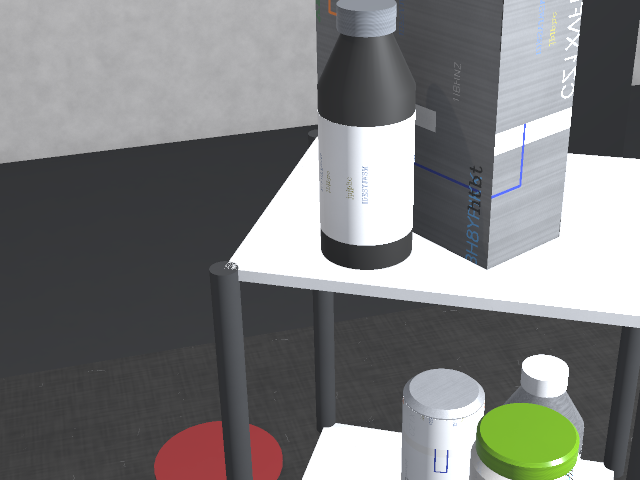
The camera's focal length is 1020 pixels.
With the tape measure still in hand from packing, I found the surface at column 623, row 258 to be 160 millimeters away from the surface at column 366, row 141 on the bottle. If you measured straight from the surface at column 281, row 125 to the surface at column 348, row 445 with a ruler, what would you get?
2670 millimeters

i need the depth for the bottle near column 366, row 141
518 millimeters

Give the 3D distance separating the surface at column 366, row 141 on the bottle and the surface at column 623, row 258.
160 millimeters

